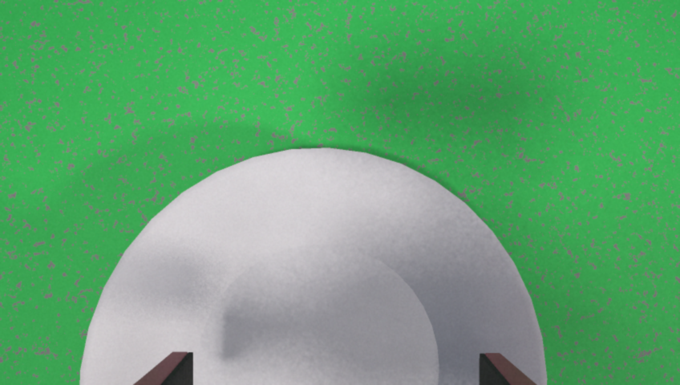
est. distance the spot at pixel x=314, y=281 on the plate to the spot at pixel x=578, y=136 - 13.9 centimetres
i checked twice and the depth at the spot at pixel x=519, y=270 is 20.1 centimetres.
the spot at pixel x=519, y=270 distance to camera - 20.1 centimetres
